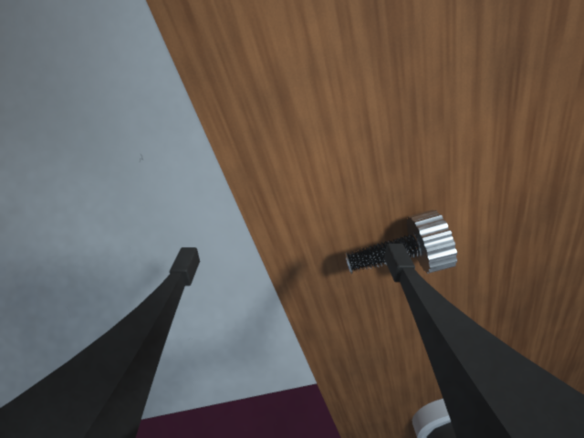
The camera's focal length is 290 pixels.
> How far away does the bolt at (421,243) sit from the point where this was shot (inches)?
7.1
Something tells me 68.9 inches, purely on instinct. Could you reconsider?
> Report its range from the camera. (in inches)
7.1
